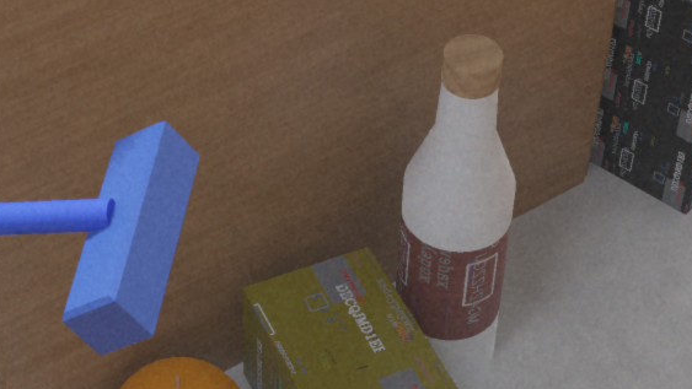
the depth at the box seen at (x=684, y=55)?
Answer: The box seen at (x=684, y=55) sits about 1.149 m away.
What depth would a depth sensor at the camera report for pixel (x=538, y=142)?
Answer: Approximately 1.183 m.
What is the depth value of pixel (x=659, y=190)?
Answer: Around 1.231 m.
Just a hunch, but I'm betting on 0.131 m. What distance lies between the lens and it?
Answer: The camera is 1.231 m from pixel (x=659, y=190).
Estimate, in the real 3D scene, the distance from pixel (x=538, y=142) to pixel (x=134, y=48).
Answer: Around 0.347 m.
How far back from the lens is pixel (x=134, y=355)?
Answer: Estimated at 1.069 m.
